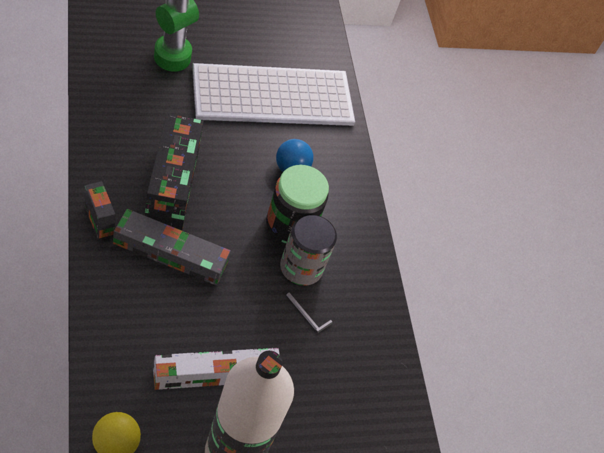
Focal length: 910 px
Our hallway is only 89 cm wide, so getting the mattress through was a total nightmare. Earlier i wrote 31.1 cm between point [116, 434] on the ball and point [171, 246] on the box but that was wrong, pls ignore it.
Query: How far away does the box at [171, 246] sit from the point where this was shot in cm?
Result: 146 cm
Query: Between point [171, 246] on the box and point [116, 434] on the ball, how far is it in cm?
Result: 33.3 cm
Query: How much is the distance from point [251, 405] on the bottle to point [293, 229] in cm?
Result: 39.8 cm
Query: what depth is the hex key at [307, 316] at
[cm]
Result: 147.7 cm
